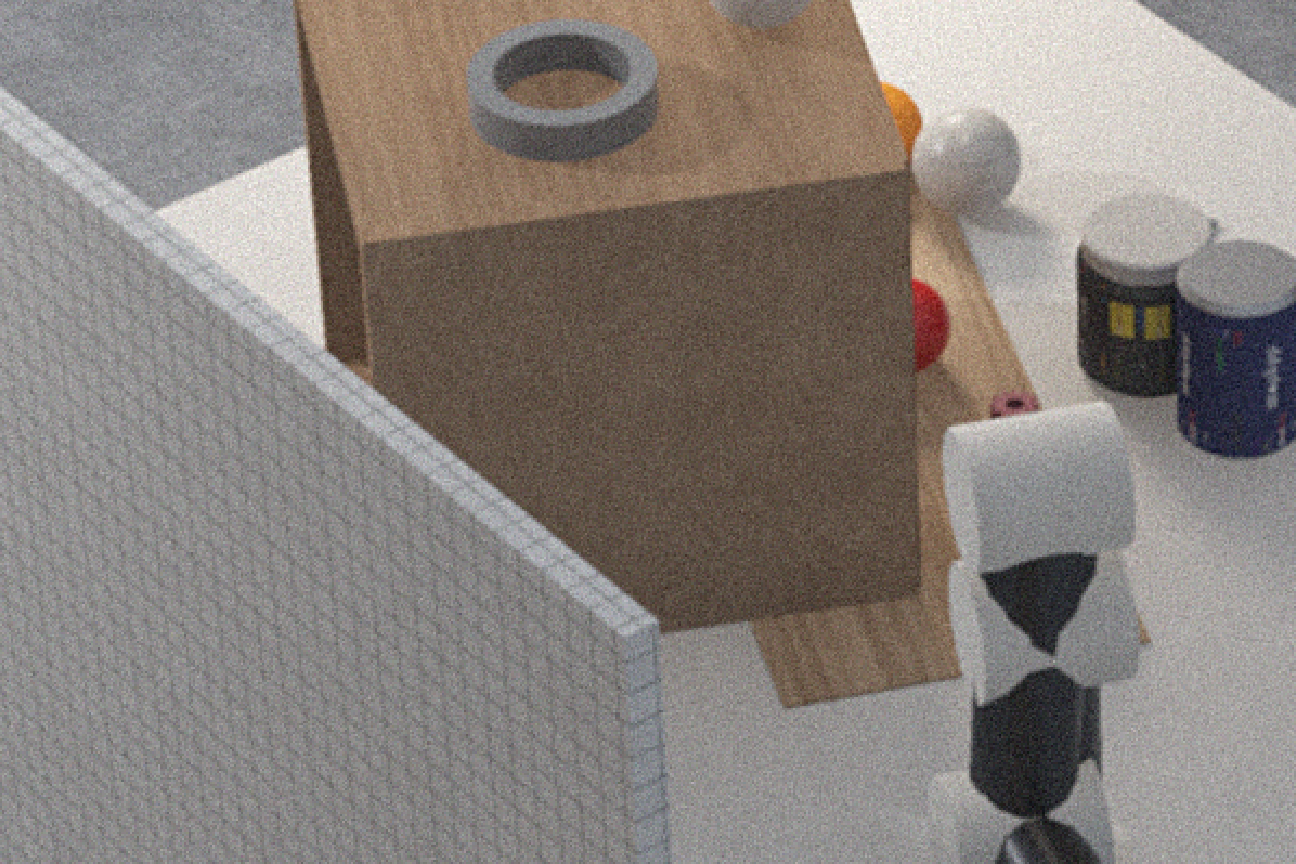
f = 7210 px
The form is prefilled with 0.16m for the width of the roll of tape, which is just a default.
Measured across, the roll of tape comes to 0.1m.
